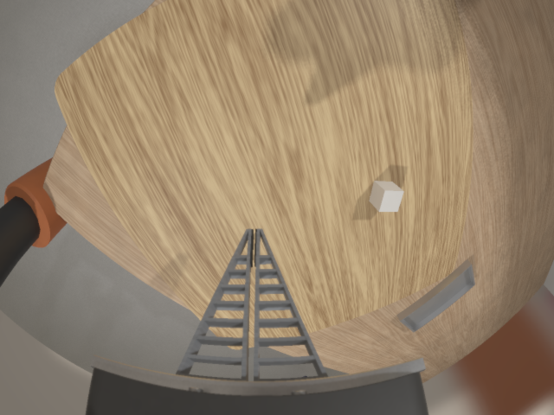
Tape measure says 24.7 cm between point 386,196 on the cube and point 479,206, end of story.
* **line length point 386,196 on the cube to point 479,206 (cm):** 24.7
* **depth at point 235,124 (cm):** 22.3
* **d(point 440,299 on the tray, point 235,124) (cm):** 56.1
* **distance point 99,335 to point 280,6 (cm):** 351.3
